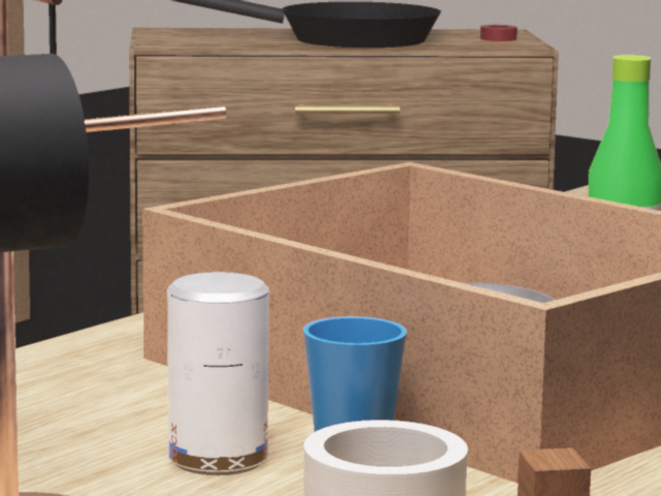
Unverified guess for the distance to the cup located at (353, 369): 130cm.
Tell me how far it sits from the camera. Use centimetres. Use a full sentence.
Measured from the camera, the cup located at (353, 369) is 125.4cm away.

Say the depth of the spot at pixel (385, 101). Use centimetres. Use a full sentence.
In camera coordinates, the spot at pixel (385, 101) has a depth of 282.3cm.

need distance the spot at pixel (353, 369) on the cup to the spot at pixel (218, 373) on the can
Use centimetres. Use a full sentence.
The vector from the spot at pixel (353, 369) on the cup to the spot at pixel (218, 373) on the can has a length of 8.7cm.

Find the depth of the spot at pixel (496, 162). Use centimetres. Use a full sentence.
In camera coordinates, the spot at pixel (496, 162) has a depth of 285.6cm.

